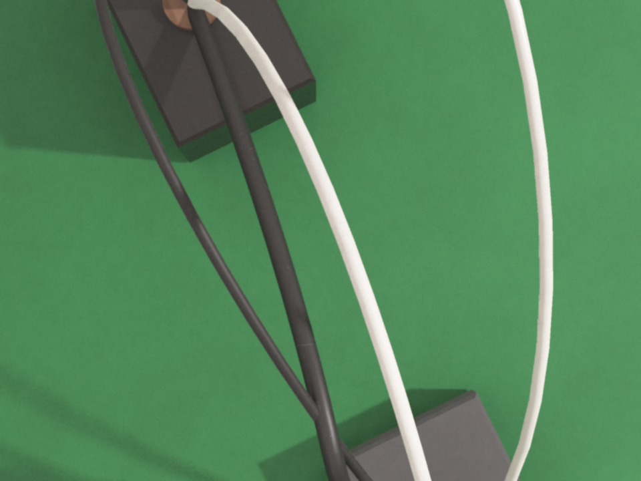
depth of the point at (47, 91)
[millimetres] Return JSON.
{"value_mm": 756}

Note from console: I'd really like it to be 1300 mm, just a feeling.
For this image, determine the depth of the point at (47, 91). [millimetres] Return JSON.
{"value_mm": 756}

